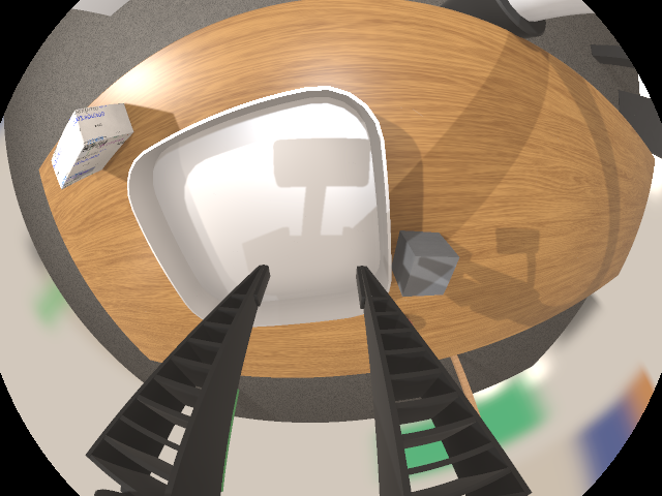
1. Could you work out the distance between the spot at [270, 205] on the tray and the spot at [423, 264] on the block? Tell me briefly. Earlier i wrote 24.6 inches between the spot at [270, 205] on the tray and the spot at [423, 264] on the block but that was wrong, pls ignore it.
About 5.8 inches.
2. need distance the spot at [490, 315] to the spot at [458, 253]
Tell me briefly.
7.6 inches or so.
